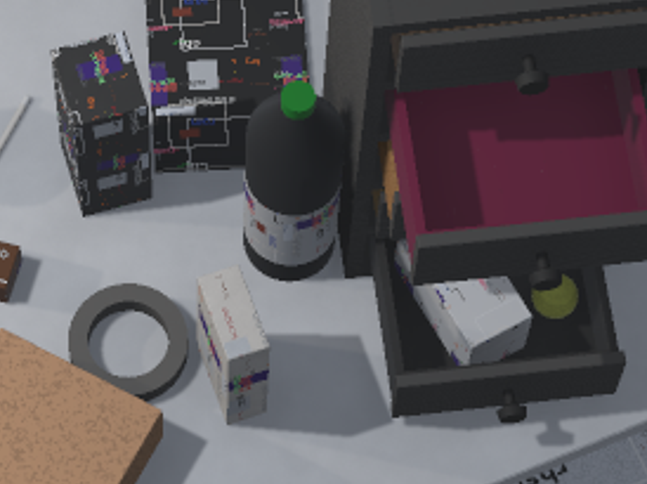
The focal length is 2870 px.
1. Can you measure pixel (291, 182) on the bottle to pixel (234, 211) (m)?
Approximately 0.24 meters.
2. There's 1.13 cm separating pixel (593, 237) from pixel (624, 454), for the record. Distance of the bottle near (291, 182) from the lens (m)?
It's about 2.53 meters away.
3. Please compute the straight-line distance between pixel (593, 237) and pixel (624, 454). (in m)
I think there's been a mix-up: it looks like 1.13 meters, not 1.13 cm.
